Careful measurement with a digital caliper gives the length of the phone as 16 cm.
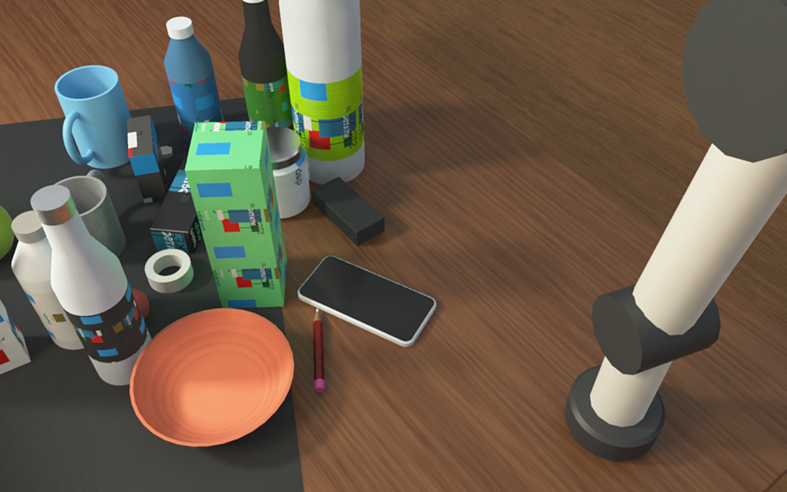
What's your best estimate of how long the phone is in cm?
16
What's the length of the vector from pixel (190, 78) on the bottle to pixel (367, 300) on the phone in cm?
40.9
